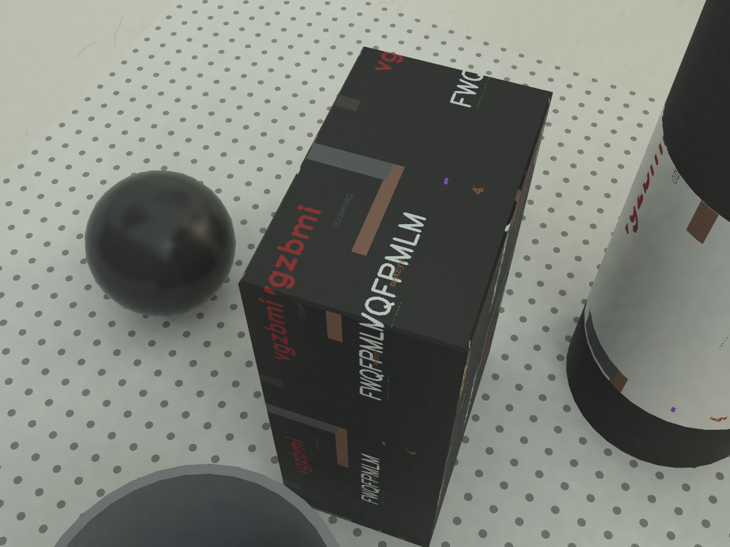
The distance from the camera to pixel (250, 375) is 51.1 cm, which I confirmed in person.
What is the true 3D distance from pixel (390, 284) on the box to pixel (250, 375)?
The vector from pixel (390, 284) on the box to pixel (250, 375) has a length of 24.3 cm.
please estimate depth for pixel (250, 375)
The distance from the camera to pixel (250, 375) is 51.1 cm.
